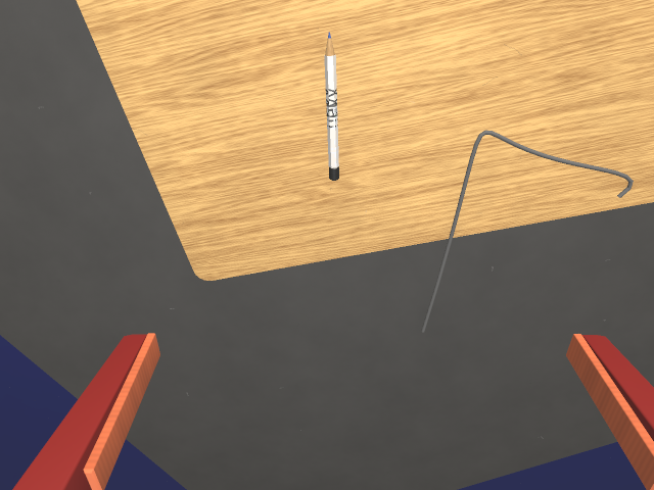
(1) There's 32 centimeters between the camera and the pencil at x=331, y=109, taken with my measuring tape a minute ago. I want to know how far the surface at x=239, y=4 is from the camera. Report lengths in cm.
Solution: 29 centimeters
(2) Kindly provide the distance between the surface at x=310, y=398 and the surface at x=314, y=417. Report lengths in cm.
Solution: 3 centimeters
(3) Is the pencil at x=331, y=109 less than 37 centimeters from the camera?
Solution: yes
